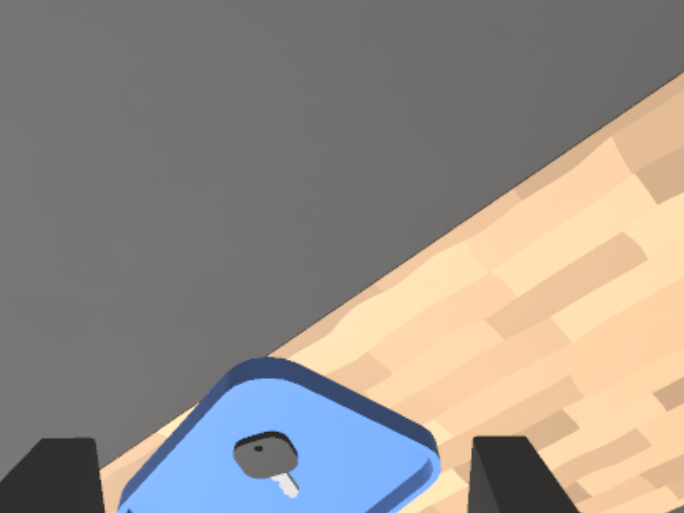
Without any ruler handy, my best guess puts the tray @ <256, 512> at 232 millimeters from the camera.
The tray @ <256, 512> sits 303 millimeters from the camera.
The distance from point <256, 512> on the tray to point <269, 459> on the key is 46 millimeters.
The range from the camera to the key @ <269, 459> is 275 millimeters.
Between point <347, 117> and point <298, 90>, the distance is 17 millimeters.
